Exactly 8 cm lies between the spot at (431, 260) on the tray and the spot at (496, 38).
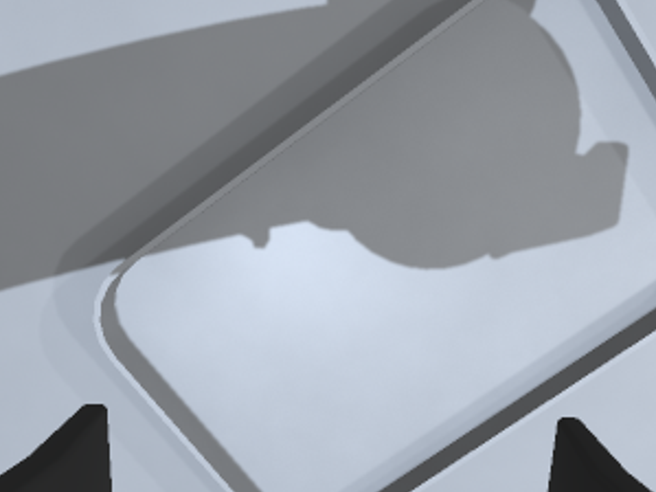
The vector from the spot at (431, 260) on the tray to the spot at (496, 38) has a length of 8 cm.
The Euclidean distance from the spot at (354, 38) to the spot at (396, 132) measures 3 cm.
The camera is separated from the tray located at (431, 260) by 22 cm.
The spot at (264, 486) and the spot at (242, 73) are 16 cm apart.
